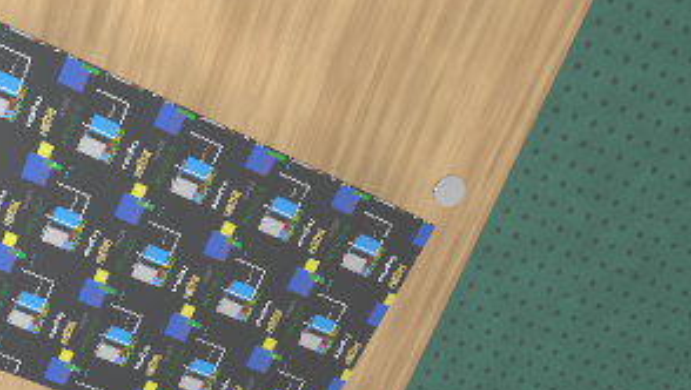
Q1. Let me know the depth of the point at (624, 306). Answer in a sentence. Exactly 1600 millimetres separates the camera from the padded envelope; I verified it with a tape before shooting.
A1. The depth of the point at (624, 306) is 1373 millimetres.

